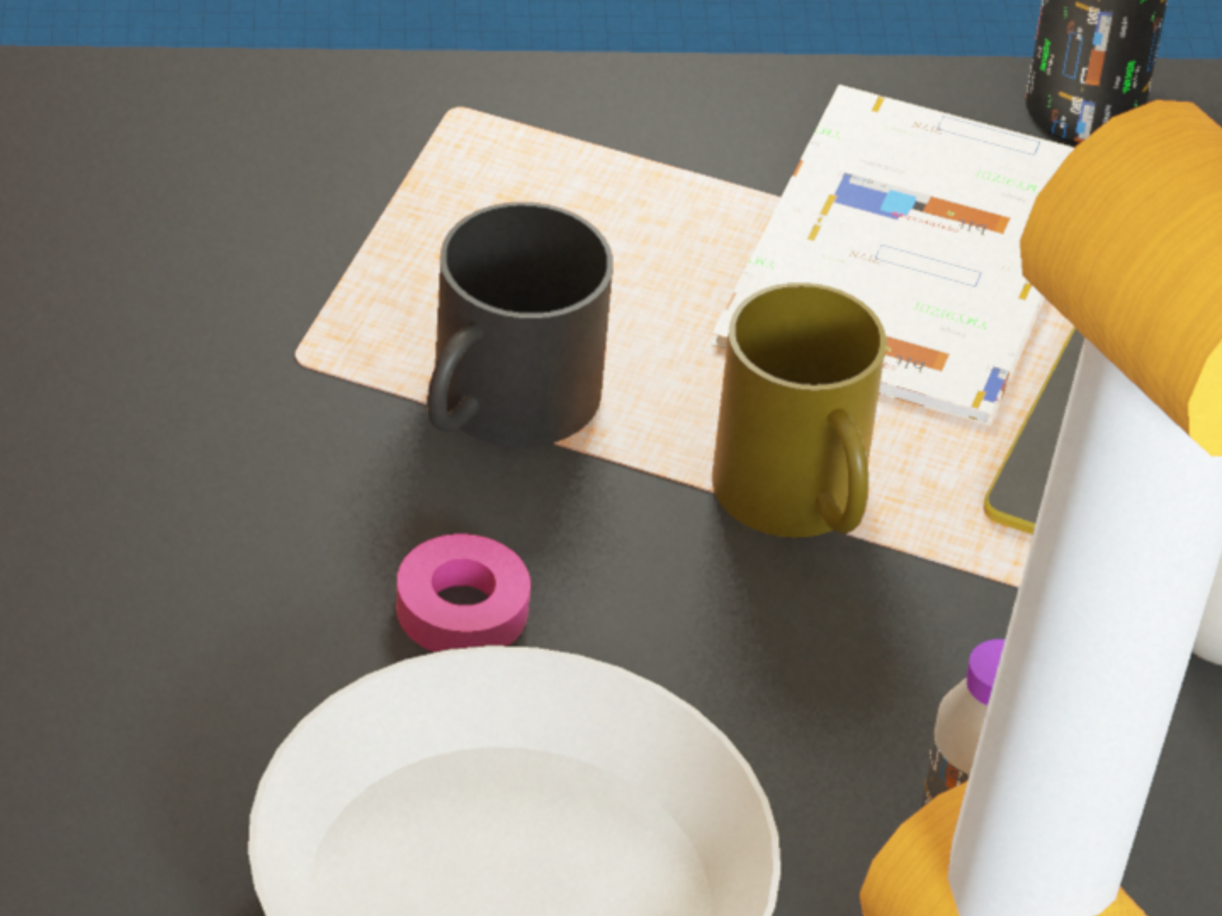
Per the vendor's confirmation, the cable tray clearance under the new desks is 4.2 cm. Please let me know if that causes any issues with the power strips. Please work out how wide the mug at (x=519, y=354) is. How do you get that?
Distance from the camera ≈ 206.2 cm
Edge pixels: (438, 316), (607, 332)
Span in the image = sqrt((607 - 438)^2 + (332 - 316)^2) = 170 px
Focal length ≈ 4090 px
Actual span = distance from the camera * span in the image / focal length = 206.2 * 170 / 4090 = 8.6 cm
